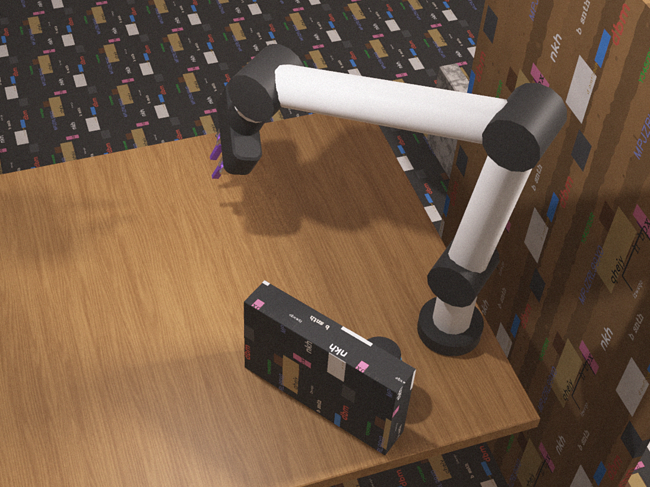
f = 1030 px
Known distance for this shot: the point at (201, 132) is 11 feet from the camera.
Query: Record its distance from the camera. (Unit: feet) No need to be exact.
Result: 11 feet
